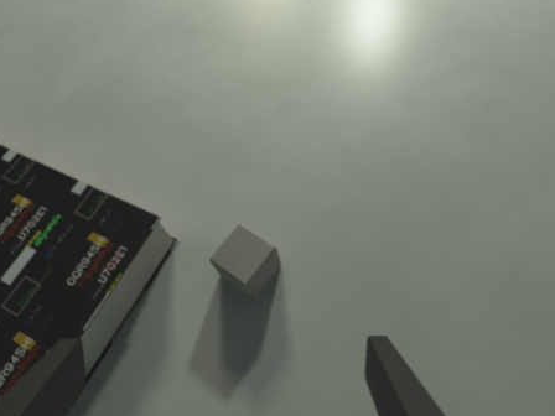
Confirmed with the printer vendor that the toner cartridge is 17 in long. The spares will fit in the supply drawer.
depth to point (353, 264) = 8.8 in
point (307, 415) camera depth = 7.6 in
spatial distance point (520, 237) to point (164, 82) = 9.5 in
